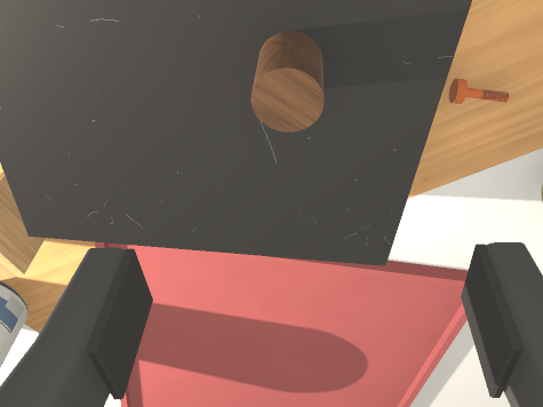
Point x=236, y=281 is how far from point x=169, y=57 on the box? 19.9 centimetres
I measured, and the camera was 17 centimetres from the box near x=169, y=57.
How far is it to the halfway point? 8.5 centimetres
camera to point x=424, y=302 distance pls 33.7 centimetres
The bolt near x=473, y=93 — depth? 22 centimetres
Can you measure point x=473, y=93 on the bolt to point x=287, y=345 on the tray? 24.5 centimetres
